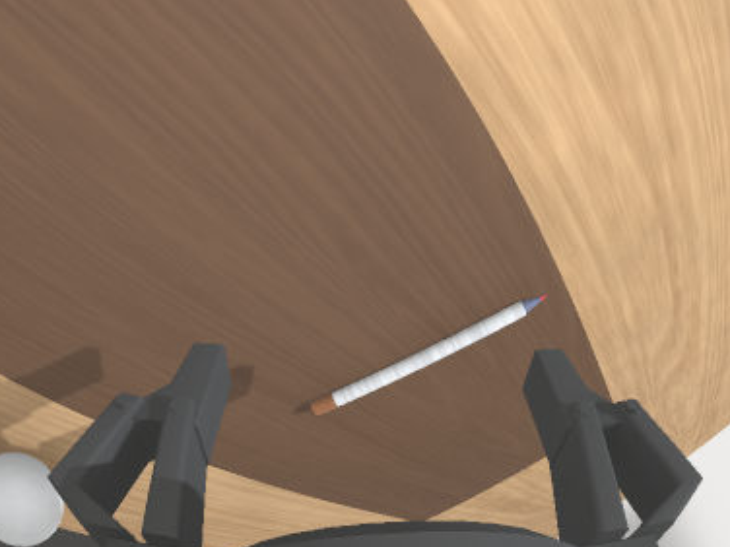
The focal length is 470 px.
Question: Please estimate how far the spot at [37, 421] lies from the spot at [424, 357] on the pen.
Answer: about 19.2cm

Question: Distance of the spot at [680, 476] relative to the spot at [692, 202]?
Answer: about 17.5cm

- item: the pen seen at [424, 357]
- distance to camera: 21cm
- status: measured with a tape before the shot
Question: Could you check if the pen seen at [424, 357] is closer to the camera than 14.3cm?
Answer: no

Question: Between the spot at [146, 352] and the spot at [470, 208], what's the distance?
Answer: about 13.5cm

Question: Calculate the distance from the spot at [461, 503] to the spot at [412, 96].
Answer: about 38.5cm

